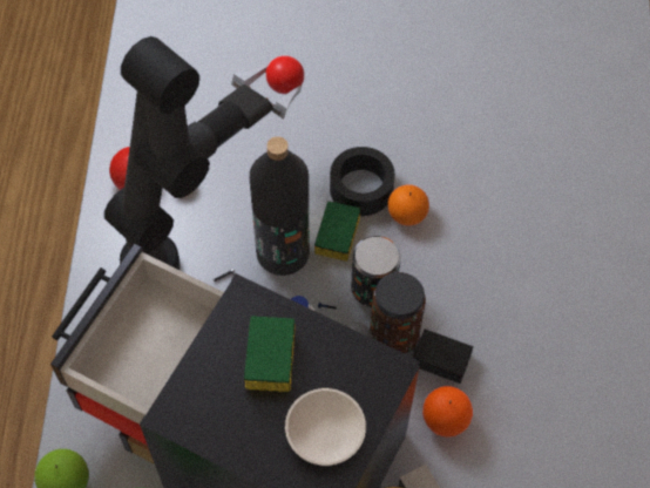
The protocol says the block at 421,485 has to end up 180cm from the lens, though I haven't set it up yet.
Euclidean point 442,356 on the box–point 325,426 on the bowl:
36cm
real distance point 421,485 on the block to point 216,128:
59cm
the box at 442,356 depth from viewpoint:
175cm
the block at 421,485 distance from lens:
164cm
